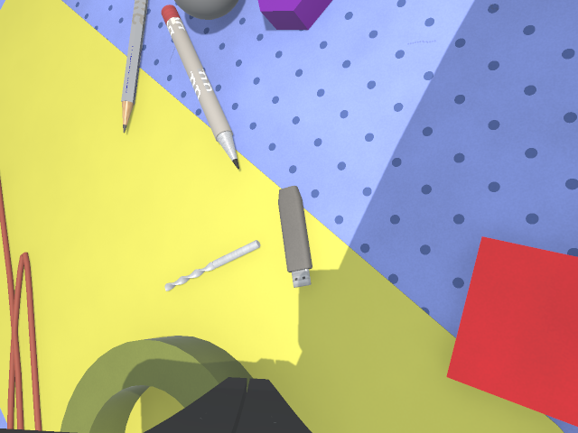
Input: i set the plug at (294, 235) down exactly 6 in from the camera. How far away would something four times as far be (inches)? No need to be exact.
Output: 24 in
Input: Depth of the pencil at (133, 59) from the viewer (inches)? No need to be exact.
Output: About 8 in
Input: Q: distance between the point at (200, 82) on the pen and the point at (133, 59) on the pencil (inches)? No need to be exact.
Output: About 2 in
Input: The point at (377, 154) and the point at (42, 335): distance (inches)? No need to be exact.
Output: About 7 in
